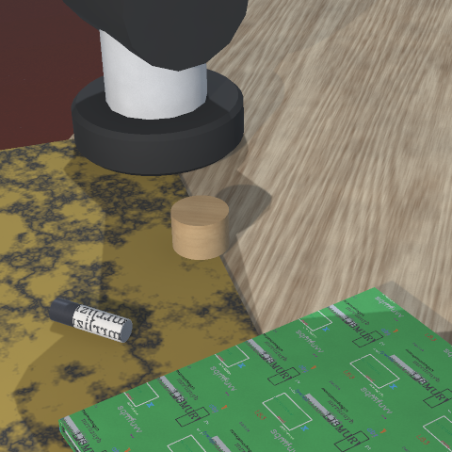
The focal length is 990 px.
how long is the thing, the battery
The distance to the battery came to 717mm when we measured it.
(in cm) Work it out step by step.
Depth = 71.7 cm, as given
Endpoints: (50, 307), (130, 332)
Span in pixels = √((130 - 50)² + (332 - 307)²) = 84 px
Physical span = depth · span in pixels / focal length = 71.7 · 84 / 990 = 6.1 cm
